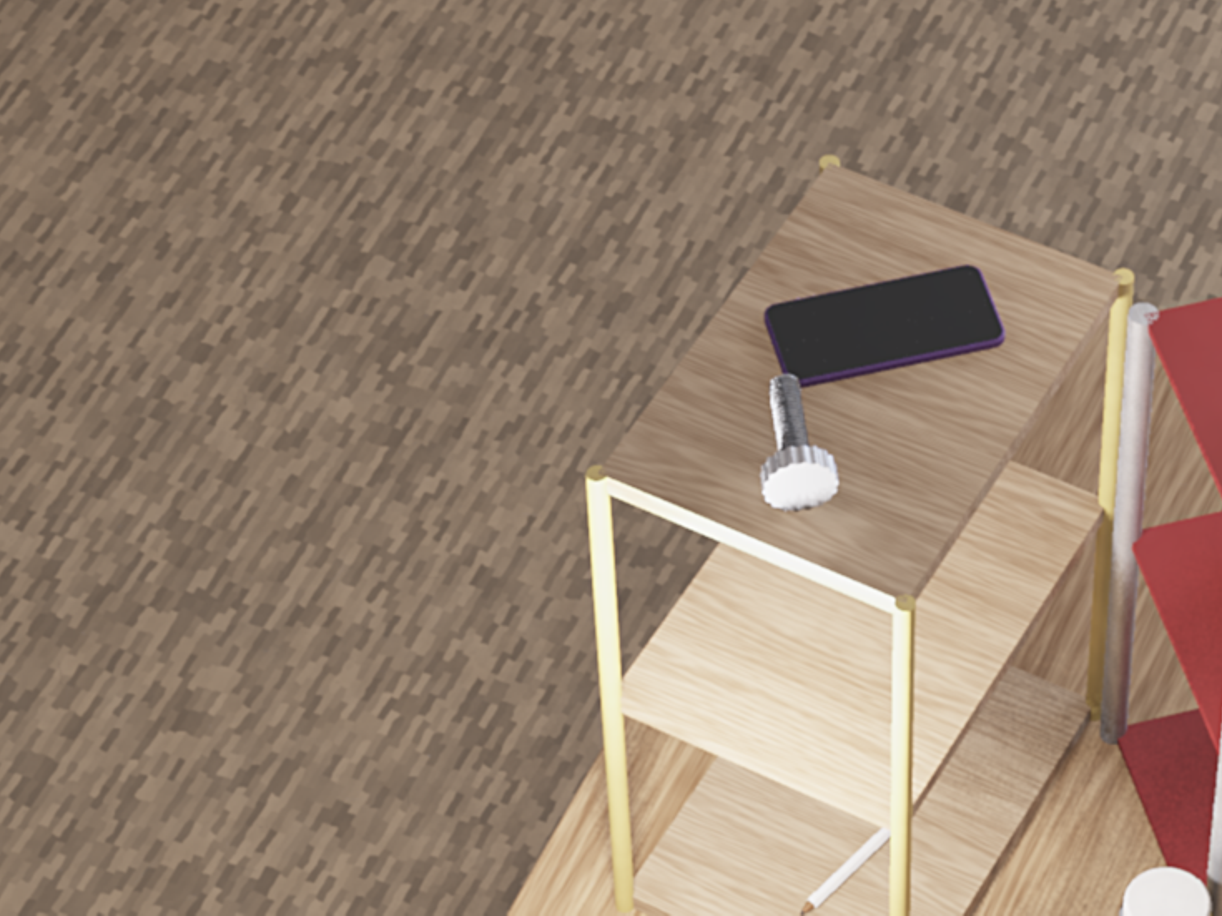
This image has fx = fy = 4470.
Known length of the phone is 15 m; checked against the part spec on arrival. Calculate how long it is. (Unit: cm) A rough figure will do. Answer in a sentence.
It looks closer to 15 cm, so I'd double-check that 15 m.

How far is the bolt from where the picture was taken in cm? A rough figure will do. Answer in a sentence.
I'd say 283 cm.

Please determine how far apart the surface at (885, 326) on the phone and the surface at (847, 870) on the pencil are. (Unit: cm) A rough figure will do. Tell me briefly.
Straight line: 48 cm.

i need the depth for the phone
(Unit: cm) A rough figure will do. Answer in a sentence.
It's about 295 cm away.

